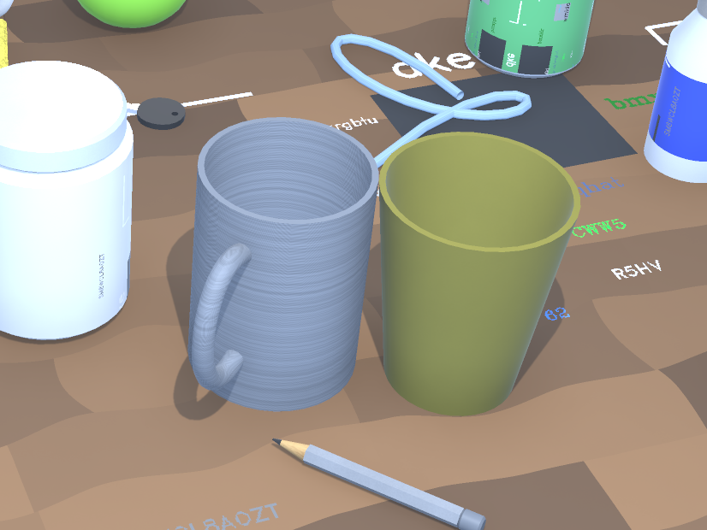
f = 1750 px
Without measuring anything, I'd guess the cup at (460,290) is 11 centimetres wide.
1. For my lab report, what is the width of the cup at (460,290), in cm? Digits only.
7.9
